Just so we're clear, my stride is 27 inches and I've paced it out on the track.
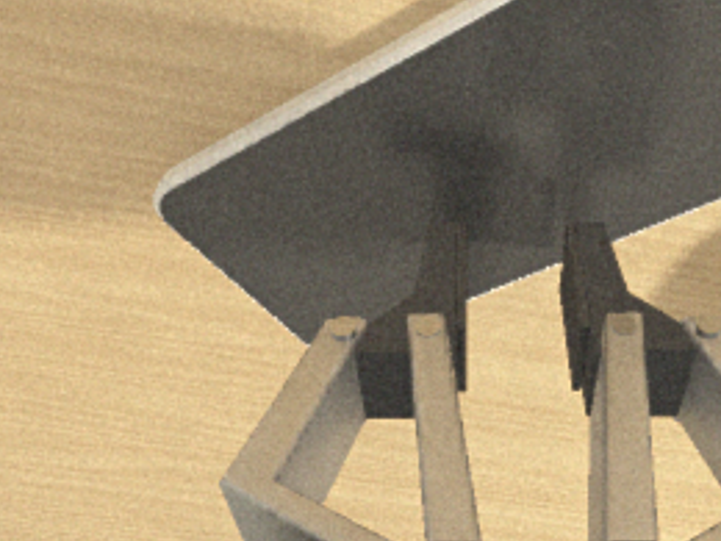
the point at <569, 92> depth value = 6 inches
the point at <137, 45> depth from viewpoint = 6 inches
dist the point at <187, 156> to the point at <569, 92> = 4 inches
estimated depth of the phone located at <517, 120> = 6 inches
